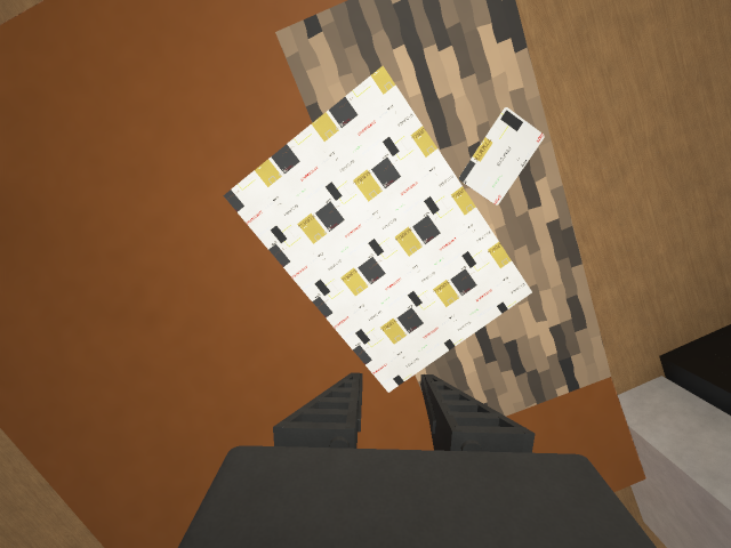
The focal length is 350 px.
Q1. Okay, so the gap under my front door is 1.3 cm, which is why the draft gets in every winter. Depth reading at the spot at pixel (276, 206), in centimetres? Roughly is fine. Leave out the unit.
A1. 37

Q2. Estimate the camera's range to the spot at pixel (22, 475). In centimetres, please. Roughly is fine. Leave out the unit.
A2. 136

